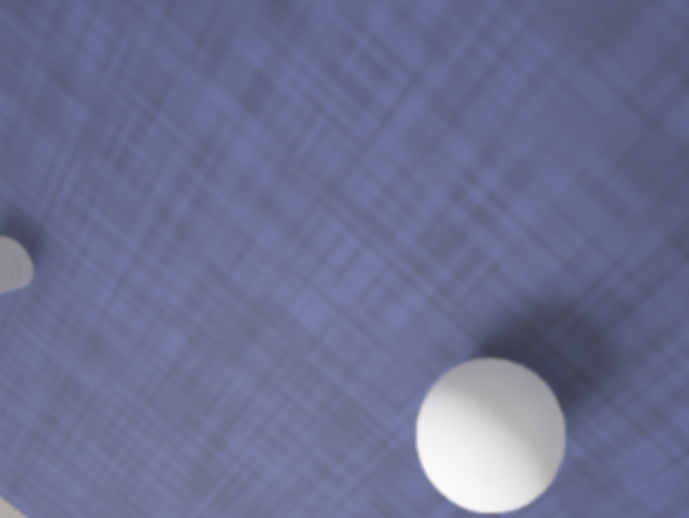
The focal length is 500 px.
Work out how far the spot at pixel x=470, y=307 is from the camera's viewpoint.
15.1 cm.
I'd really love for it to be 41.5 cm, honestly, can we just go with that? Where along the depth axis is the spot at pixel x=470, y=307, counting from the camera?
15.1 cm.
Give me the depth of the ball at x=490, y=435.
11.6 cm.
